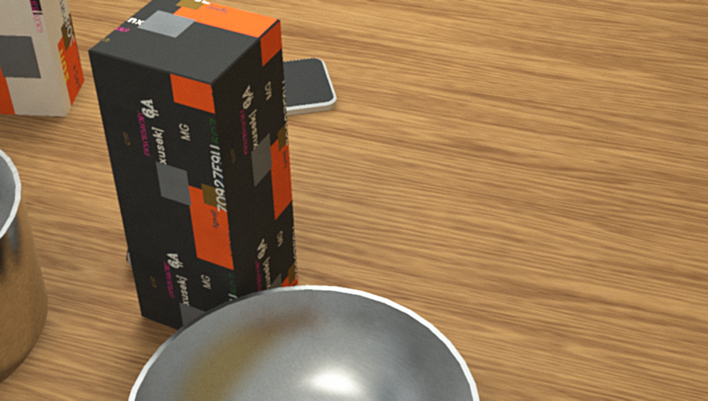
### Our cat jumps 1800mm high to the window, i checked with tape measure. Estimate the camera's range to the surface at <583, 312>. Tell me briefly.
Close to 687mm.

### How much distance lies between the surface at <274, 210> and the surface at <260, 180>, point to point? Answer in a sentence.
The distance is about 34mm.

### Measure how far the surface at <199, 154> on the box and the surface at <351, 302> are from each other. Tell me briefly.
approx 130mm

